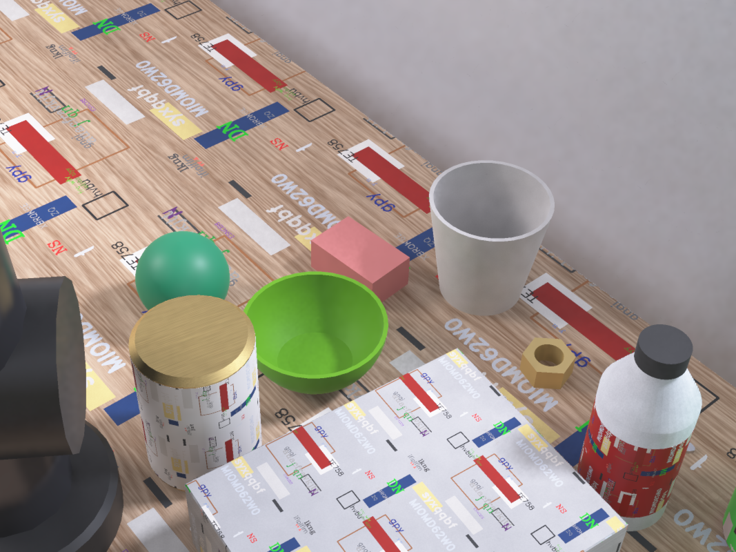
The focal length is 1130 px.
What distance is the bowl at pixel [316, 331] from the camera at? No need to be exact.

0.81 m

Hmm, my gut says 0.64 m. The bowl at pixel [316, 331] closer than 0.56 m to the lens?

No

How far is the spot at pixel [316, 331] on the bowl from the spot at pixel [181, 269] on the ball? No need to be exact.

0.11 m

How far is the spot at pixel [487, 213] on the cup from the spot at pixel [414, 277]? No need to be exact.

0.07 m

